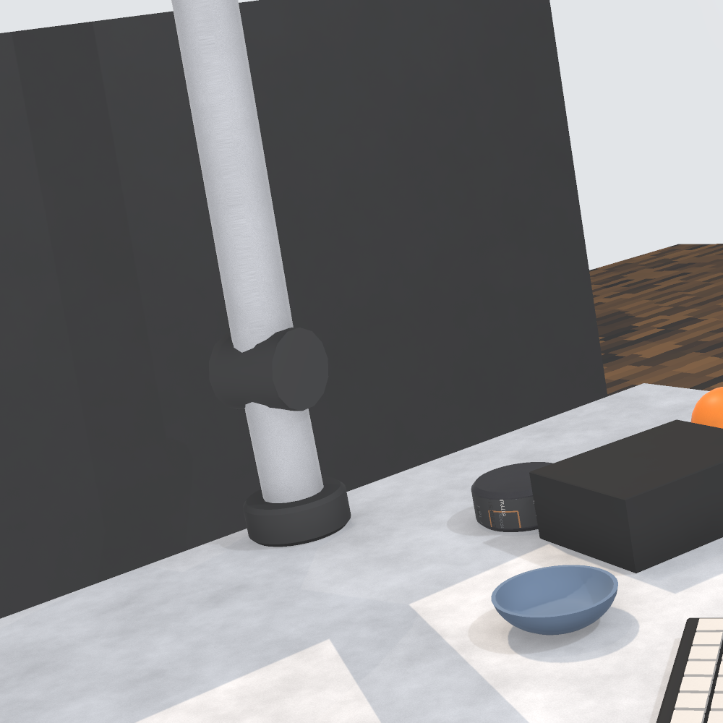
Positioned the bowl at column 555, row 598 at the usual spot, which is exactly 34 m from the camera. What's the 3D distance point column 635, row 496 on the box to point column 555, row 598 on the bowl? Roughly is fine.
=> 4 in
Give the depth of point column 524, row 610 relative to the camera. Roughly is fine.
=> 34 in
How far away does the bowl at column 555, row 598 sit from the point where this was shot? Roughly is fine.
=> About 34 in, going by the photo. Is 34 m a typo?
